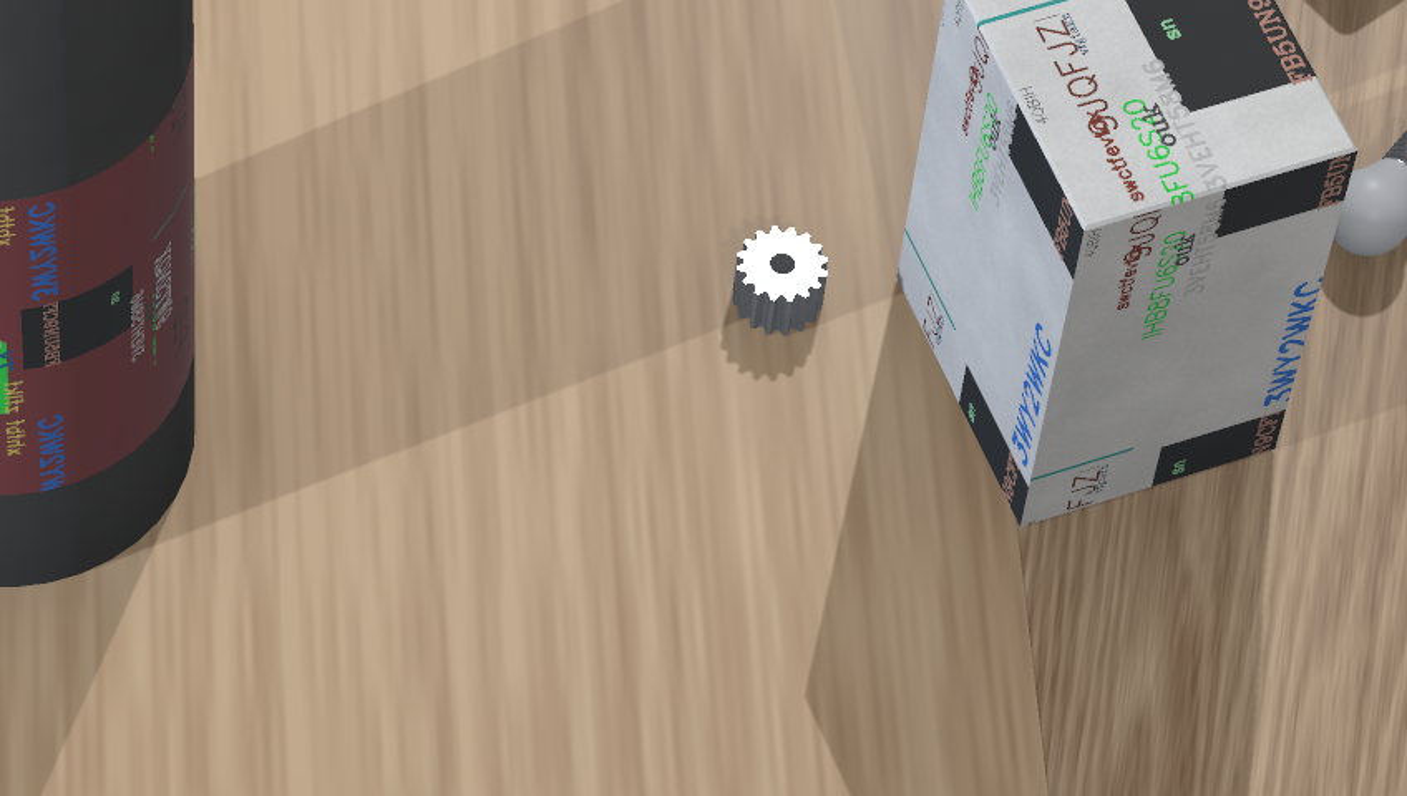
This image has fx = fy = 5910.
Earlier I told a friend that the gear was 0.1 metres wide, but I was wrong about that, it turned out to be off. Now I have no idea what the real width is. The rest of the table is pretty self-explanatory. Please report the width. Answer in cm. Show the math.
Depth: about 141.3 cm
Edges: (736, 274), (823, 287)
Apparent size = sqrt((823 - 736)^2 + (287 - 274)^2) = 88 px
True size = depth * apparent size / focal length = 141.3 * 88 / 5910 = 2.1 cm
